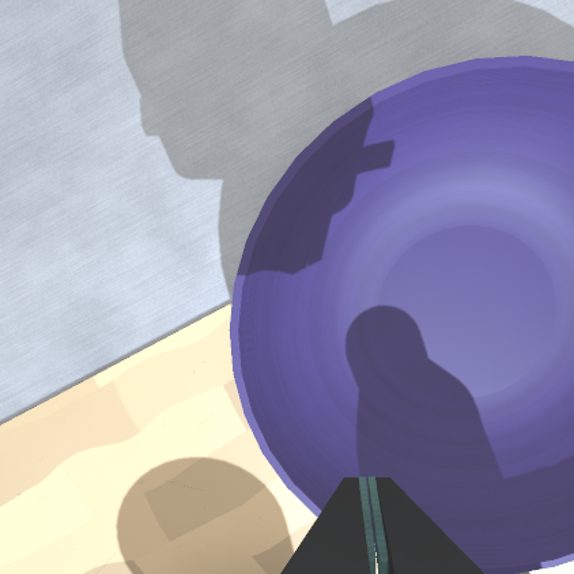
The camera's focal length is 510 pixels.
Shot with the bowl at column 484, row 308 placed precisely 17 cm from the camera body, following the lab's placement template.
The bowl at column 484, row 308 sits 17 cm from the camera.
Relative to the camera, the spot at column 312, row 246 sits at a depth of 16.1 cm.
